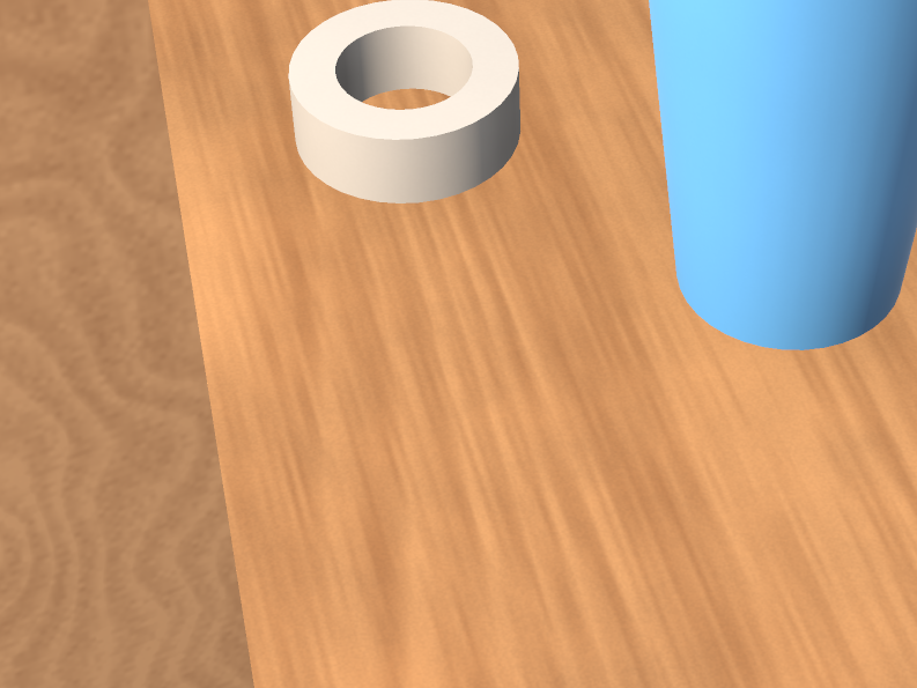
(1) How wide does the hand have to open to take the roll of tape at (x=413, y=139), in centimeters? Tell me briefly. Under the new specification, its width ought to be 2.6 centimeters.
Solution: Approximately 5.2 centimeters.
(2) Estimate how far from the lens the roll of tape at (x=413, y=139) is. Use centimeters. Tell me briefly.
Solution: Roughly 52.8 centimeters.
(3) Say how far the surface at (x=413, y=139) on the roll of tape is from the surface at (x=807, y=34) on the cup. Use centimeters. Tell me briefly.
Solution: About 12.3 centimeters.
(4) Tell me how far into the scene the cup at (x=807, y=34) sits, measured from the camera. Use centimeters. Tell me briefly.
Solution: Approximately 44 centimeters.
